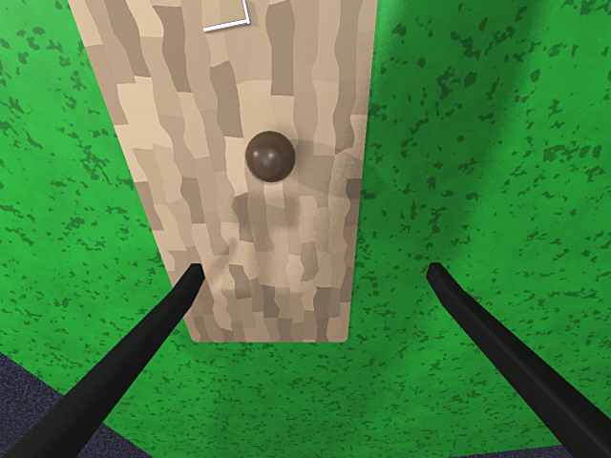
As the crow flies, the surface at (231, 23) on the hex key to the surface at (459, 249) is 31 cm.
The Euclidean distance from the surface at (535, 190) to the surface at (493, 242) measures 7 cm.
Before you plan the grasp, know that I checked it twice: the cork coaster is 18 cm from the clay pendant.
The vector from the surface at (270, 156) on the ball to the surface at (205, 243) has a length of 15 cm.
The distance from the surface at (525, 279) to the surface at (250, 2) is 40 cm.
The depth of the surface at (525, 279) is 32 cm.
